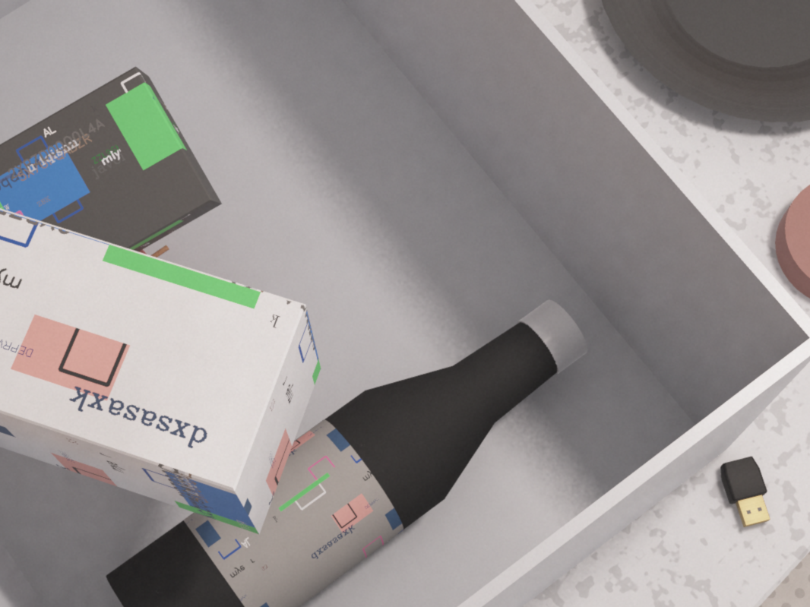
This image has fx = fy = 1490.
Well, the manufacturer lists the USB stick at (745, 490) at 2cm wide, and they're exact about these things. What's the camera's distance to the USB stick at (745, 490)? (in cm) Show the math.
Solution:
Real size: about 2.0 cm (as stated)
Edges: (727, 498), (765, 485)
Apparent size = sqrt((765 - 727)^2 + (498 - 485)^2) = 40 px
Distance = focal length * real size / apparent size = 1490 * 2.0 / 40 = 74.5 cm
